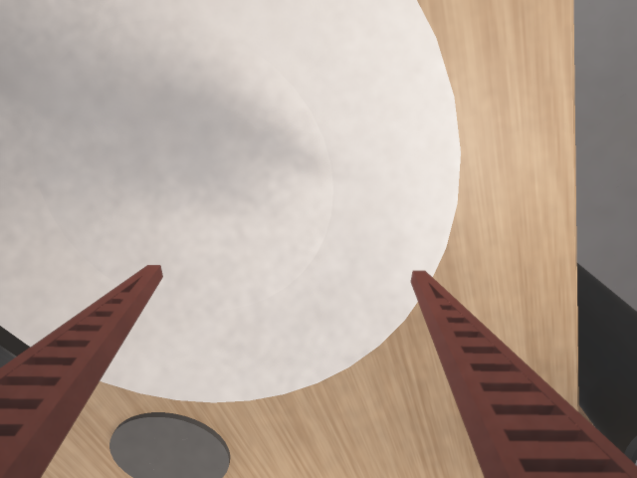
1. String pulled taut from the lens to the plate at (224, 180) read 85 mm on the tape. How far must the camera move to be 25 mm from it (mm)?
60 mm
